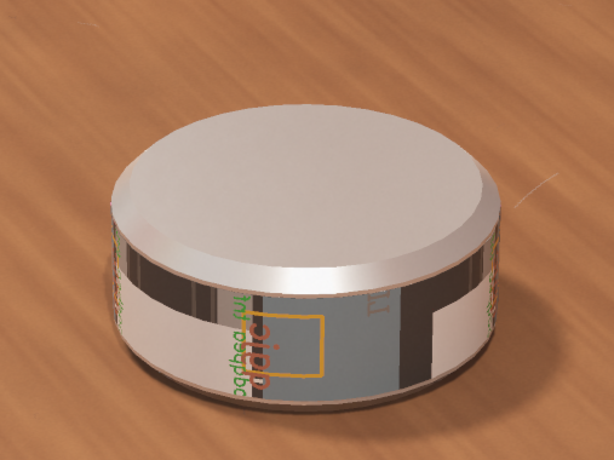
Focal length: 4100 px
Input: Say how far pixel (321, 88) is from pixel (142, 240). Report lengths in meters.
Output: My estimate is 0.148 metres.
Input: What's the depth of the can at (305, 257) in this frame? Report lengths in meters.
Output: Estimated at 0.863 metres.
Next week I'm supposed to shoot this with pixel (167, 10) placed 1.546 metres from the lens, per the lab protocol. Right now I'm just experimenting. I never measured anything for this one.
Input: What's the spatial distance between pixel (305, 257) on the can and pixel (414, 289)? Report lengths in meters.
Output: Estimated: 0.024 metres.
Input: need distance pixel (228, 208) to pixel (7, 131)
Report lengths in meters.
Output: Roughly 0.124 metres.
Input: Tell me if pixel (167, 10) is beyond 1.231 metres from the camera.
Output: no
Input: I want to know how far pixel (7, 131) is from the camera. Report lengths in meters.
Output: Roughly 0.992 metres from the viewpoint.
